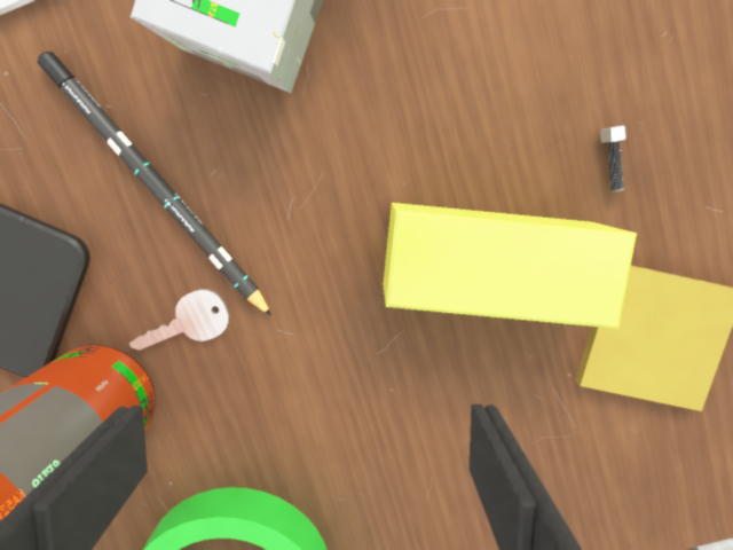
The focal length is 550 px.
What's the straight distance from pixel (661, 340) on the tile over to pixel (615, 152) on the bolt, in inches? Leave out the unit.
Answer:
3.5
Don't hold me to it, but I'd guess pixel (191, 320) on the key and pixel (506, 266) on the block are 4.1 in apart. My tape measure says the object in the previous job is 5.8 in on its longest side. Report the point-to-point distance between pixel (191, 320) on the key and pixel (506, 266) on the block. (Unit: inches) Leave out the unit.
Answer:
5.8
